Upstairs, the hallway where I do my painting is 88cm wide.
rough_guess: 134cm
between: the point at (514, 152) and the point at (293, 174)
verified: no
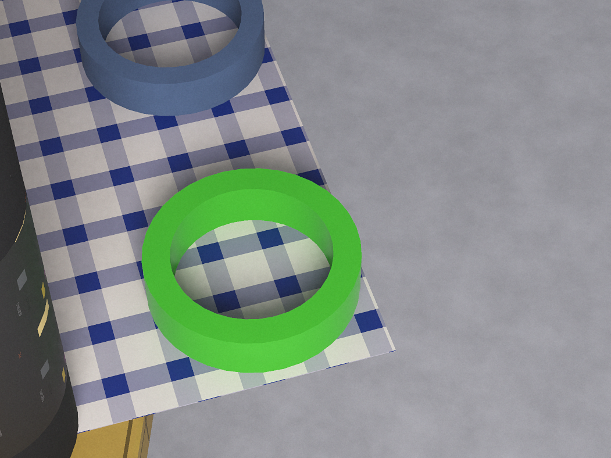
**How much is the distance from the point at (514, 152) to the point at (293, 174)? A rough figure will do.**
The distance is about 129cm.

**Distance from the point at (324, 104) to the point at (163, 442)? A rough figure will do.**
~56cm

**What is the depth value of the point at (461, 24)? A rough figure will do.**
Maybe 212cm.

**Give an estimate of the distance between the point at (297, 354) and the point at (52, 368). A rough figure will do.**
Just about 12cm.

